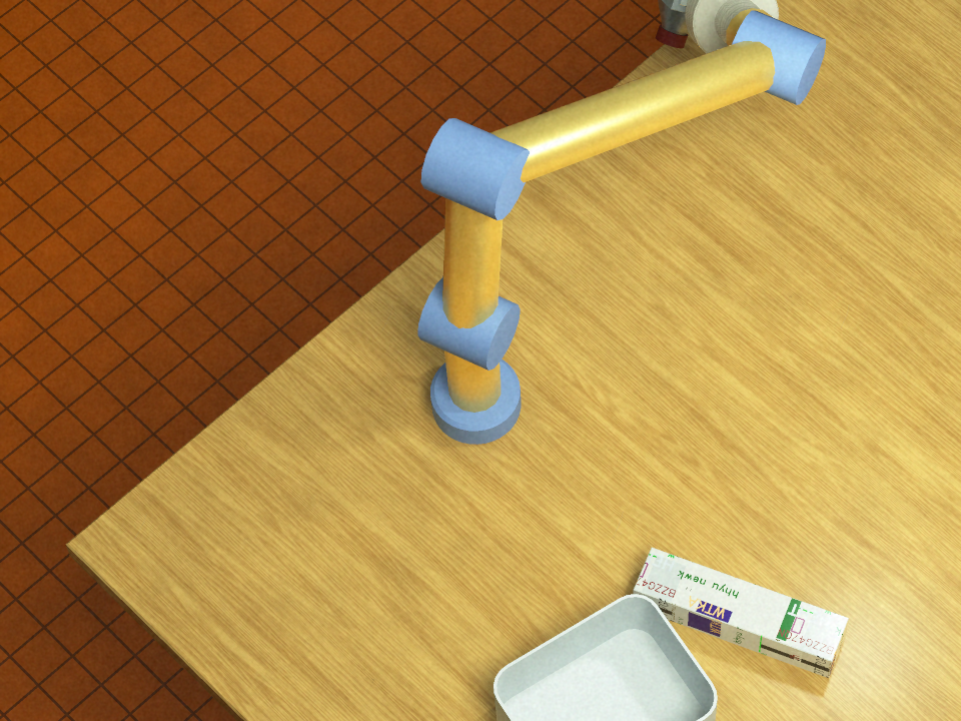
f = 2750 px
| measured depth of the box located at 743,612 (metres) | 2.5 |
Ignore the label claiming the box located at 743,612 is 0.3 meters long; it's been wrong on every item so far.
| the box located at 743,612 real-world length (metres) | 0.2 |
